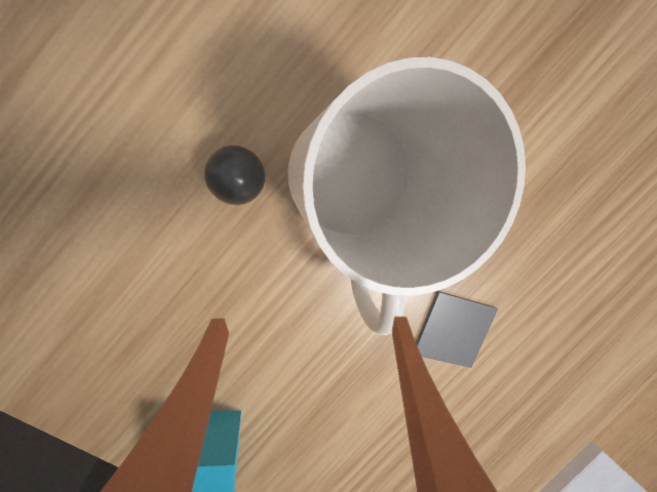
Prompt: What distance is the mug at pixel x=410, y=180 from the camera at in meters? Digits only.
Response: 0.215

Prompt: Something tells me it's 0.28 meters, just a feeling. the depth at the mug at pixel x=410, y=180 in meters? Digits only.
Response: 0.215

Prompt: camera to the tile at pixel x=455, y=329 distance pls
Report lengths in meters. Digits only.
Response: 0.256

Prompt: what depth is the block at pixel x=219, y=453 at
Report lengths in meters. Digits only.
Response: 0.208

